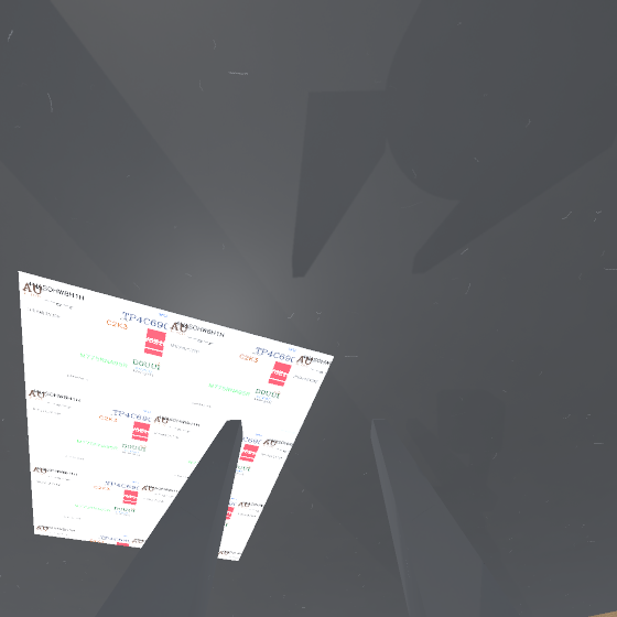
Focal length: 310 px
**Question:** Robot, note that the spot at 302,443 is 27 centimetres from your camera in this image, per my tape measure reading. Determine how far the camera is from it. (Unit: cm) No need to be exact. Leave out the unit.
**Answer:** 27

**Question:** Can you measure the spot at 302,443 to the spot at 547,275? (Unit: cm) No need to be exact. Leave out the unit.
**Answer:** 22

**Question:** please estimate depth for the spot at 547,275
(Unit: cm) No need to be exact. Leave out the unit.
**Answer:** 21

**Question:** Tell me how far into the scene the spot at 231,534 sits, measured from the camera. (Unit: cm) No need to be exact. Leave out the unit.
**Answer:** 33

